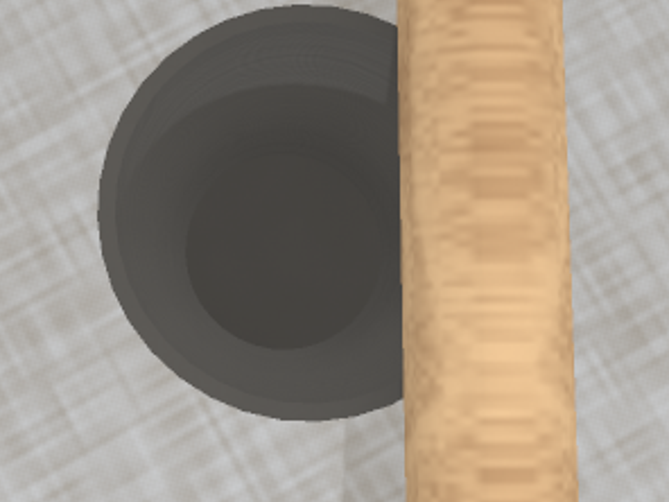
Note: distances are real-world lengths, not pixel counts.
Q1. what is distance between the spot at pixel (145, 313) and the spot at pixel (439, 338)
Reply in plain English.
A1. It's about 5.2 cm.

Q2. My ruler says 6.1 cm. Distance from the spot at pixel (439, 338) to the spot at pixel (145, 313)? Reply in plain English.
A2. 6.1 cm

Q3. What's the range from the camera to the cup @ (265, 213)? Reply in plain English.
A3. That's 39.6 cm.

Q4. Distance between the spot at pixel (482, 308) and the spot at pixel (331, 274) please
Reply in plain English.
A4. I get 12.7 cm.

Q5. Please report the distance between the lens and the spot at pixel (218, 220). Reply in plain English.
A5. 39.4 cm.

